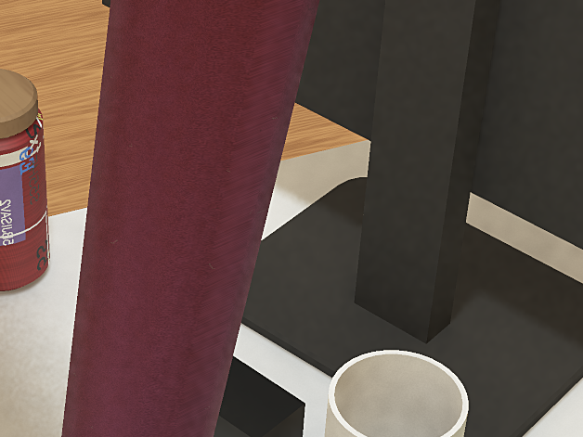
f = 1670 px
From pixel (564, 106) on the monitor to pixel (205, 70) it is 0.456 m.
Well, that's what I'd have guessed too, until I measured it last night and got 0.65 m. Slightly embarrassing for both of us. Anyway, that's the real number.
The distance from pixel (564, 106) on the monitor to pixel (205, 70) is 0.65 m.
